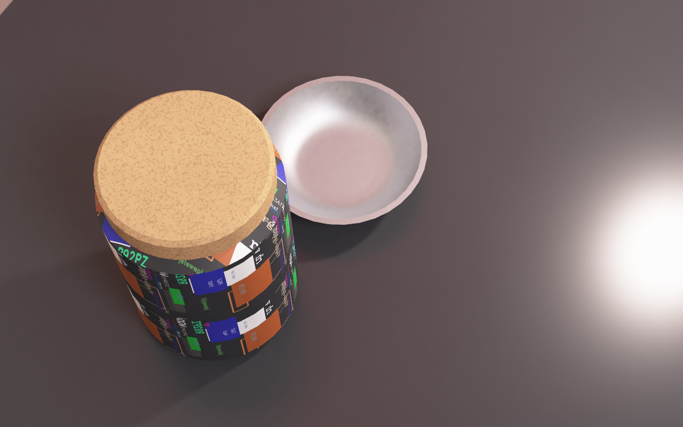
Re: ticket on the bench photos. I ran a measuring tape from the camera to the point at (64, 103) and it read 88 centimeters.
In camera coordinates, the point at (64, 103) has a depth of 88 centimeters.
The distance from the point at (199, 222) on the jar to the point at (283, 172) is 6.8 centimeters.
